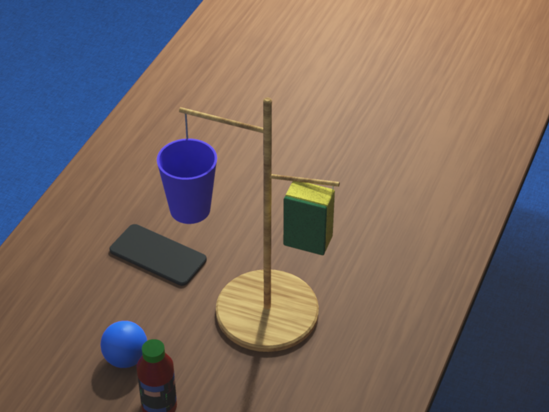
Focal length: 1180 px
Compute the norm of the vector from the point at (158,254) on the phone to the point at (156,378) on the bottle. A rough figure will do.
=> 1 ft.
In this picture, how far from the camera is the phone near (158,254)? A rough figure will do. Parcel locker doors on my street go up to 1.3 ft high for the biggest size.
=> 6 ft.
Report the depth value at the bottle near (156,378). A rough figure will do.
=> 5 ft.
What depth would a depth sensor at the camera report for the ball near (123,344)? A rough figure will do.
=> 5 ft.
